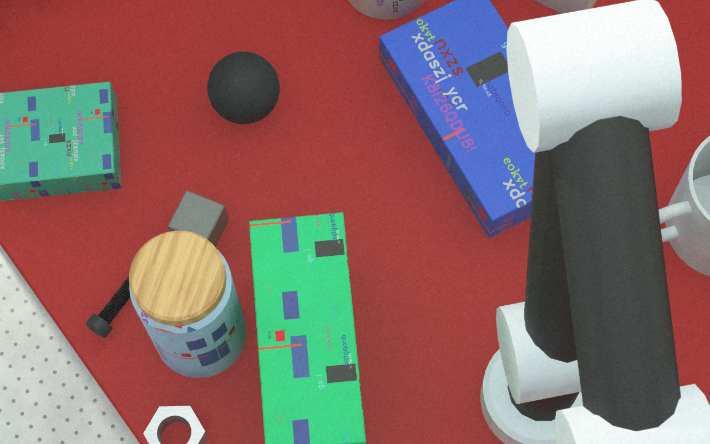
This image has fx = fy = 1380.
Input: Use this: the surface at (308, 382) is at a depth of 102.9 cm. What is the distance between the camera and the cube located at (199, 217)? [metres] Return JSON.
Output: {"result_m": 1.17}
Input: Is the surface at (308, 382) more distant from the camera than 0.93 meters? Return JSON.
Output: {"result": true}
